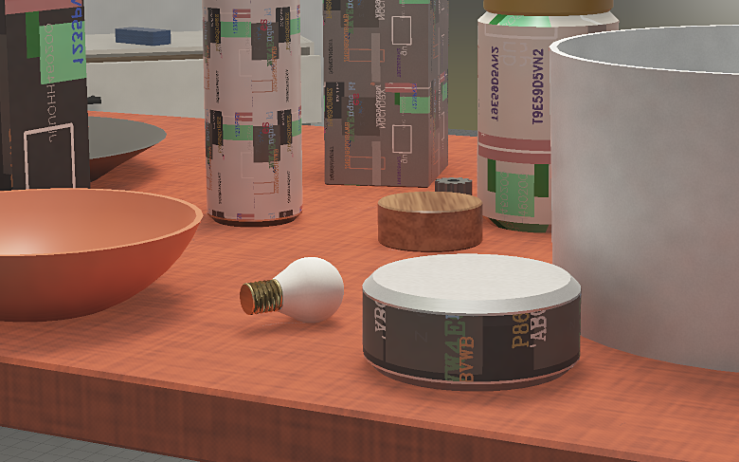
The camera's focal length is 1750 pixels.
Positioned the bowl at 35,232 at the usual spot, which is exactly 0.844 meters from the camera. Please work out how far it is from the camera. 0.844 meters
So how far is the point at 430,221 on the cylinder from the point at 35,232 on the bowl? 0.196 meters
